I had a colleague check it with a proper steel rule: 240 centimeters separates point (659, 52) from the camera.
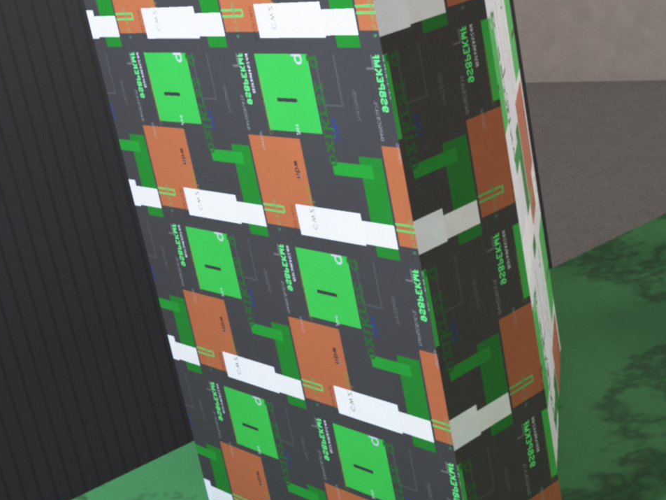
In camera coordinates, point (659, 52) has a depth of 240 centimeters.
